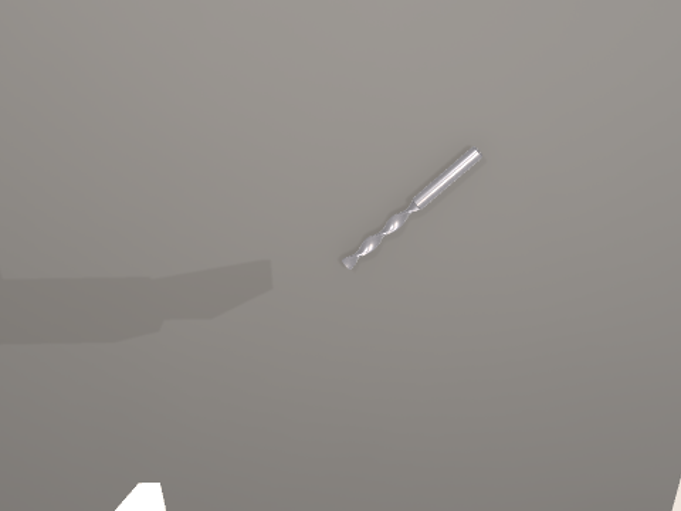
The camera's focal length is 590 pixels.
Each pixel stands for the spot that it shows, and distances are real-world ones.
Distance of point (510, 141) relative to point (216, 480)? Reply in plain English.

The vector from point (216, 480) to point (510, 141) has a length of 25.3 centimeters.

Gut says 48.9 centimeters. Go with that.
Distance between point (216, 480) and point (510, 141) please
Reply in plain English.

The segment joining point (216, 480) and point (510, 141) has a length of 25.3 centimeters.

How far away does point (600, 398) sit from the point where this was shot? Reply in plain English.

Point (600, 398) is at a depth of 31.8 centimeters.

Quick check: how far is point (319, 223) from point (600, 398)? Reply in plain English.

The straight-line distance between point (319, 223) and point (600, 398) is 18.4 centimeters.

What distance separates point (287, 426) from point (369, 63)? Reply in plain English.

Between point (287, 426) and point (369, 63), the distance is 20 centimeters.

